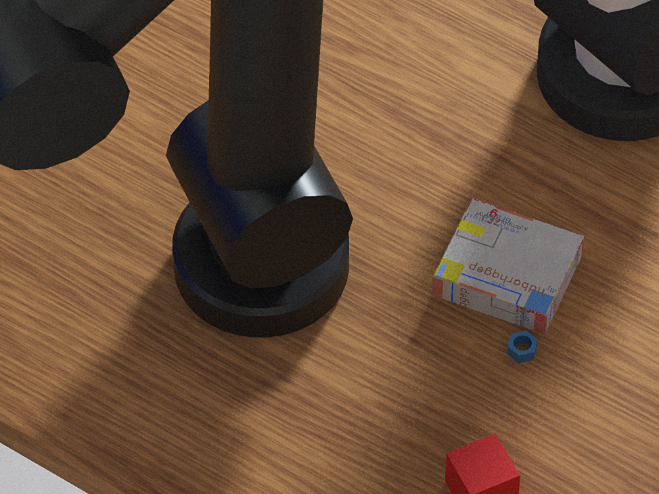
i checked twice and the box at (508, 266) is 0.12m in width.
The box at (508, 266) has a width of 0.12m.
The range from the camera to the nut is 3.24m.
